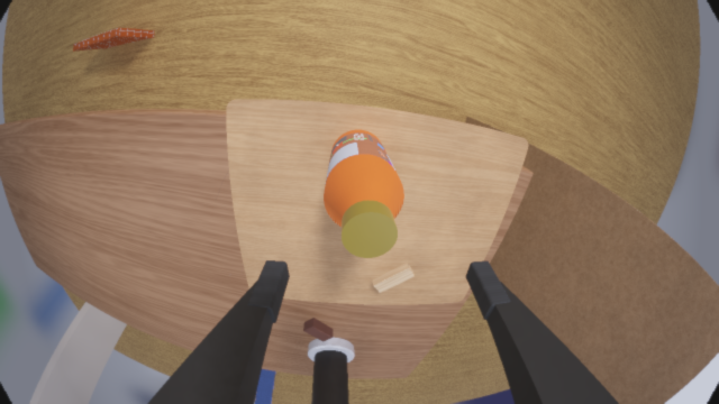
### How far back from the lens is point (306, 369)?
48.3 cm, roughly.

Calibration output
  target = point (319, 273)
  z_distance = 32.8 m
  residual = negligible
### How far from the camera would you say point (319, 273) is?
32.8 m can't be right. It looks like about 32.8 cm.

